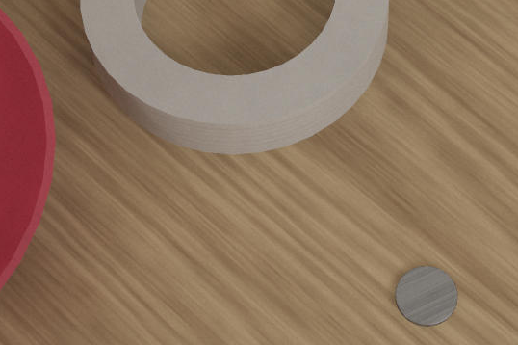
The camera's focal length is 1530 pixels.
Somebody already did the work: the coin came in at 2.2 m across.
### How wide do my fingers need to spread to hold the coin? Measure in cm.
Roughly 2.2 centimeters. The 2.2 m figure must have the wrong number or unit.

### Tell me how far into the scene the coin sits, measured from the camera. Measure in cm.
~53.4 centimeters

